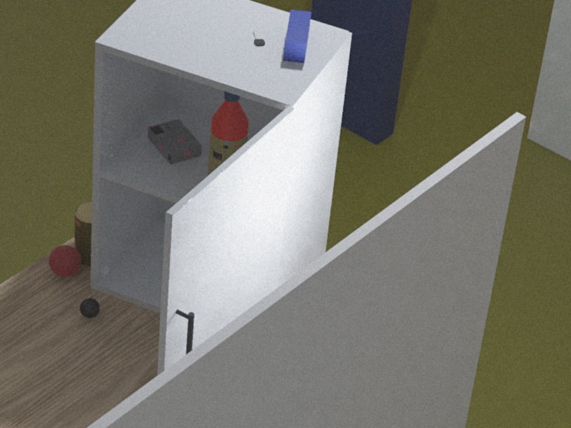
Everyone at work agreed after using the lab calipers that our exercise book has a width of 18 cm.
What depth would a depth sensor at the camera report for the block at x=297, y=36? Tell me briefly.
Close to 344 cm.
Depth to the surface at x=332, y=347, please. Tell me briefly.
Roughly 324 cm.
